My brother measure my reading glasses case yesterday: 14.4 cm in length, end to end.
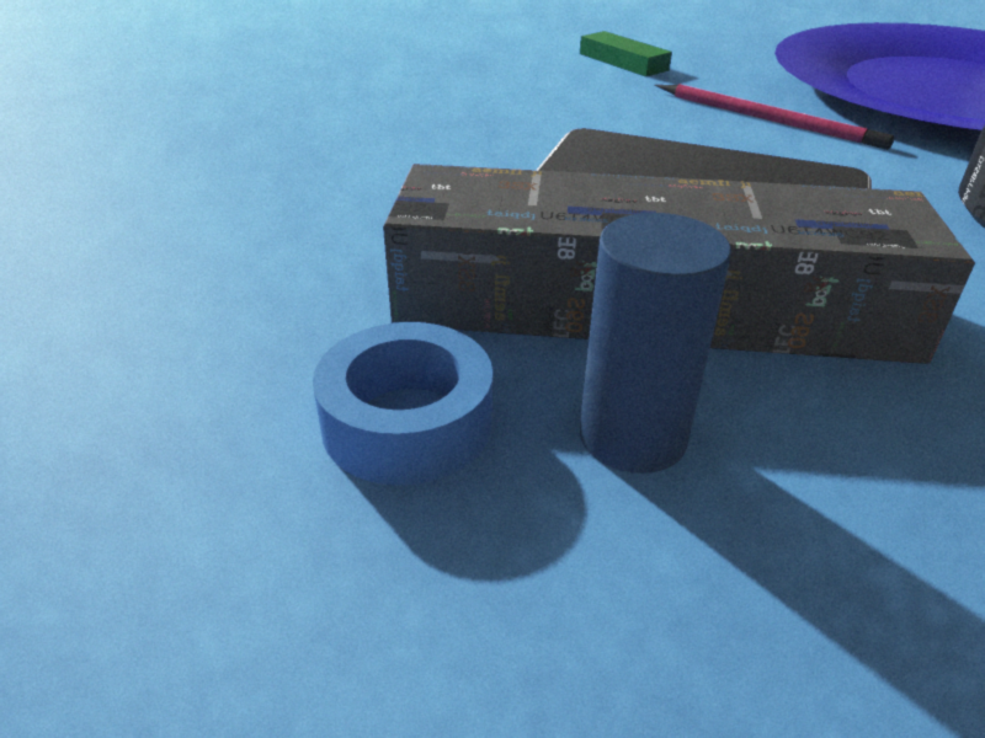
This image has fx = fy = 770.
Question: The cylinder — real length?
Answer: 6.9 cm

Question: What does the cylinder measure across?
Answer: 2.9 cm

